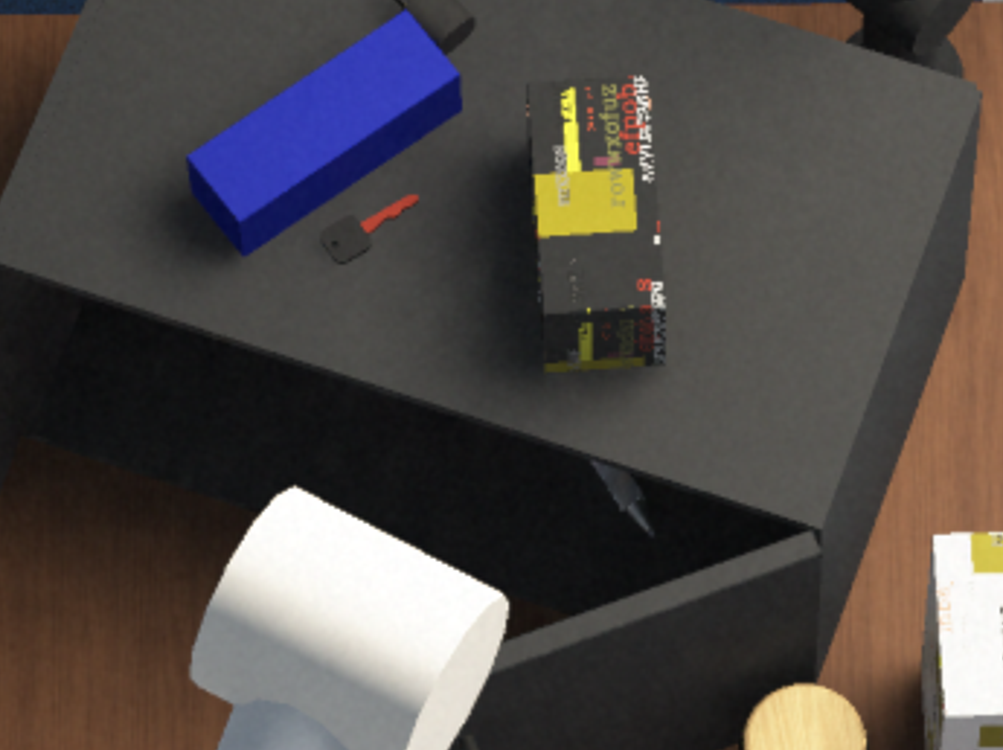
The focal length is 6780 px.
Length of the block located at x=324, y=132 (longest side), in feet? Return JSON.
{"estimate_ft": 0.5}
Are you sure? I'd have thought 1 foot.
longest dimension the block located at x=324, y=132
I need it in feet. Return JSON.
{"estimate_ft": 0.5}
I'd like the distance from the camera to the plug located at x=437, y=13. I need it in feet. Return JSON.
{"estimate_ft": 11.4}
